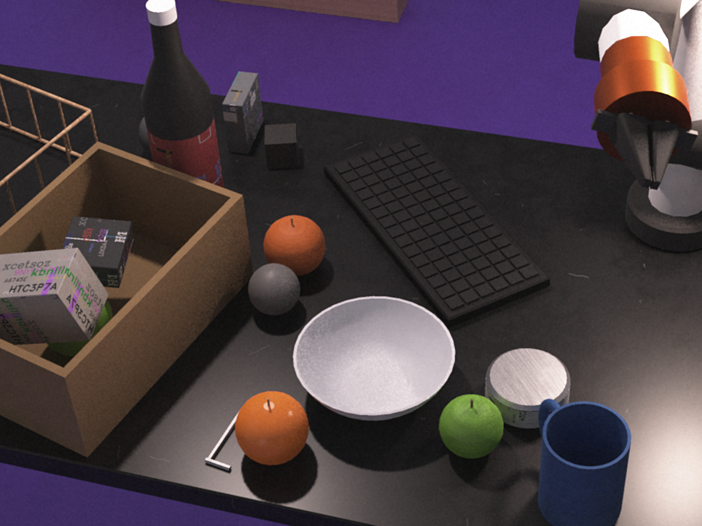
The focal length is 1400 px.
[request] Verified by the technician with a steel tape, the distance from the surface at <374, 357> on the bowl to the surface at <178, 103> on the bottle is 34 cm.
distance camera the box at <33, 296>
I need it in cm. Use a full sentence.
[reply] In camera coordinates, the box at <33, 296> has a depth of 135 cm.
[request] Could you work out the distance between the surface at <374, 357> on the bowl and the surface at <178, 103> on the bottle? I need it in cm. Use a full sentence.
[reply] From the surface at <374, 357> on the bowl to the surface at <178, 103> on the bottle it is 34 cm.
